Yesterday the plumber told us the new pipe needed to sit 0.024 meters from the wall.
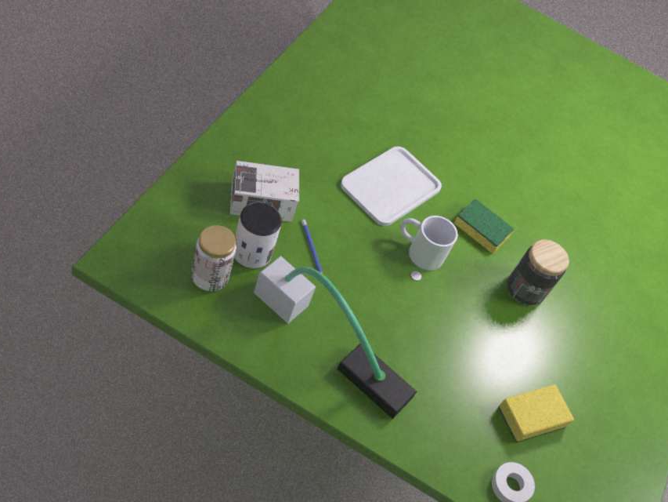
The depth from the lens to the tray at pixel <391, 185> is 1.8 meters.
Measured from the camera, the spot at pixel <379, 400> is 1.49 meters away.
